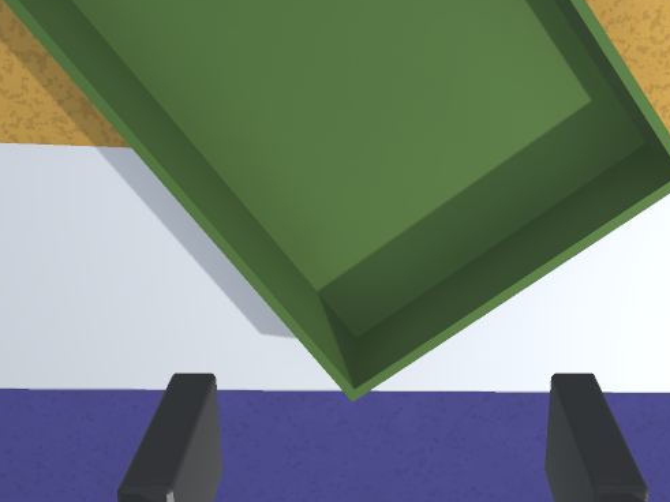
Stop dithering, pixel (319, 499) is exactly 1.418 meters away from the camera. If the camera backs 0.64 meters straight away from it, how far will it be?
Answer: 2.058 meters
